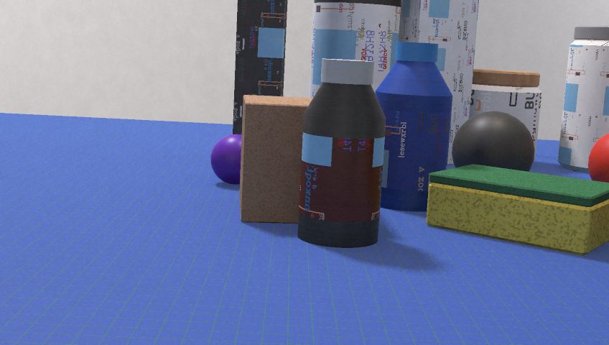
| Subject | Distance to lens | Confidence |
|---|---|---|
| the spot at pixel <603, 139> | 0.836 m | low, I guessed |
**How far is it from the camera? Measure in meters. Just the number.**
0.646

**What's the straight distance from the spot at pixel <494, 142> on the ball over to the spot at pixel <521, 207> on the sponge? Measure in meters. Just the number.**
0.155

